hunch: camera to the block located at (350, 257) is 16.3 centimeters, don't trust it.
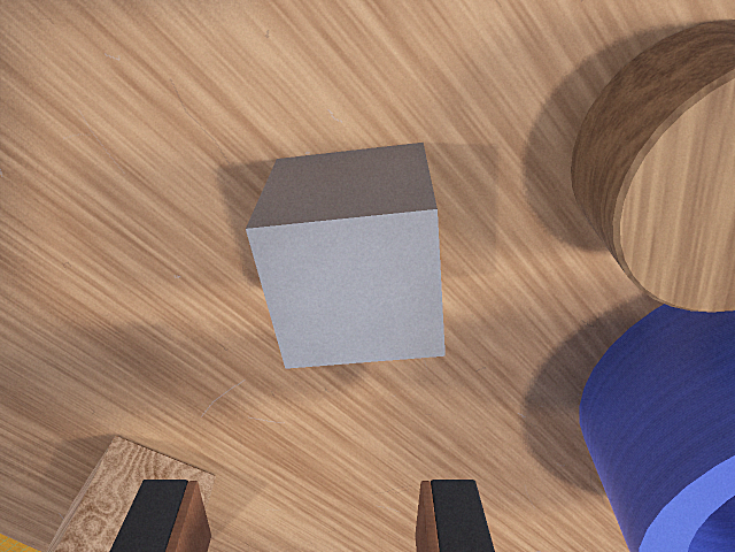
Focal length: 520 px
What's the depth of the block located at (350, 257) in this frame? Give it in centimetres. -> Looks like 10.1 cm.
